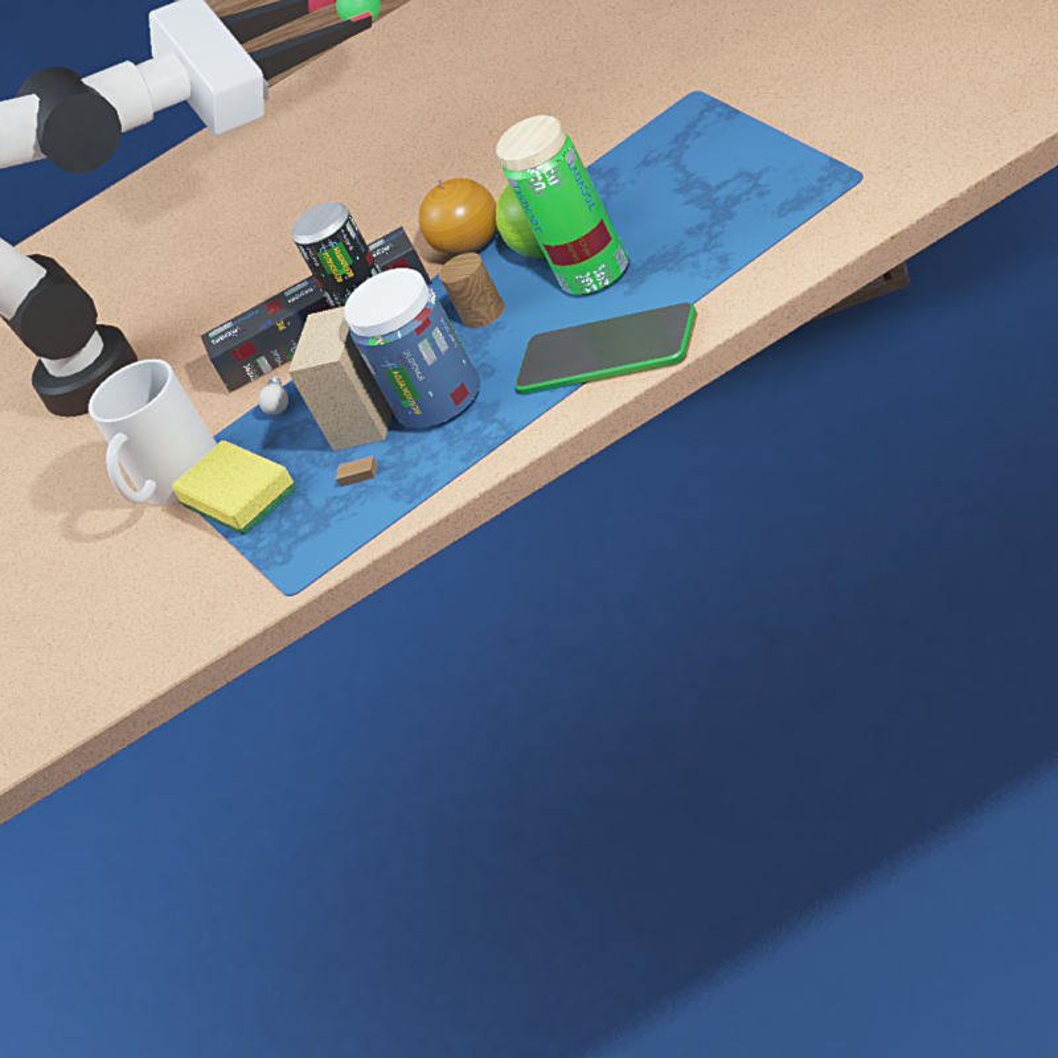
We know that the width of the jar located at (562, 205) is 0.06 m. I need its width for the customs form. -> 0.06 m wide.
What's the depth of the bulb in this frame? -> The depth is 2.83 m.
